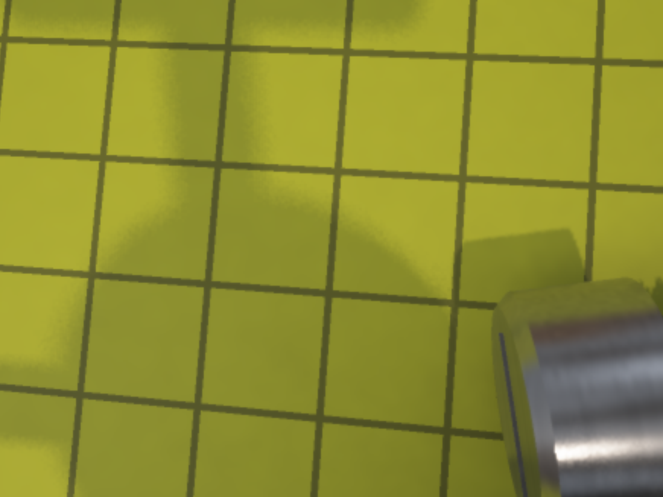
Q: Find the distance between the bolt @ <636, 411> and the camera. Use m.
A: 0.109
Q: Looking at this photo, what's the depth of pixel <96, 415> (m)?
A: 0.15
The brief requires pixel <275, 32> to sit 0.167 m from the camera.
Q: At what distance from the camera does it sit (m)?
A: 0.154
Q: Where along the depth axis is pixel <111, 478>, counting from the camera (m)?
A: 0.149
